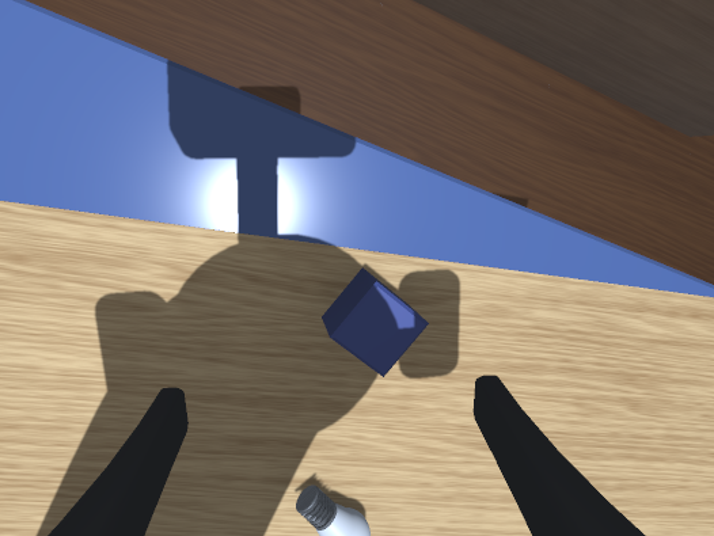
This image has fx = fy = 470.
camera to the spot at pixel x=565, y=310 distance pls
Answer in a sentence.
The spot at pixel x=565, y=310 has a depth from the camera of 23.6 cm.

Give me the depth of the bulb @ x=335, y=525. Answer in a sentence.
The bulb @ x=335, y=525 sits 21.5 cm from the camera.

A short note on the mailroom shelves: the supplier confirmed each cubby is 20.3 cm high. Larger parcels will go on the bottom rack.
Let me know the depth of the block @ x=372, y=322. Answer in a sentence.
The camera depth at the block @ x=372, y=322 is 18.7 cm.

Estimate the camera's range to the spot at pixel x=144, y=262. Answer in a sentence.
Measured from the camera, the spot at pixel x=144, y=262 is 19.2 cm away.

